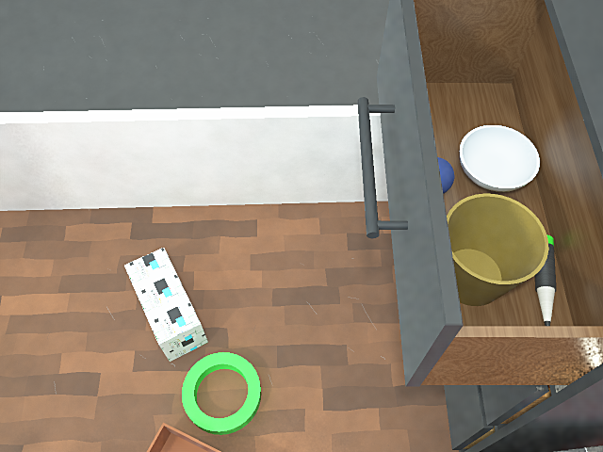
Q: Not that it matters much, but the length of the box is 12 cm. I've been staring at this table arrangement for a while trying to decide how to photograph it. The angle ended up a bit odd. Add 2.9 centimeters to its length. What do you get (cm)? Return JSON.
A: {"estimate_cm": 14.9}
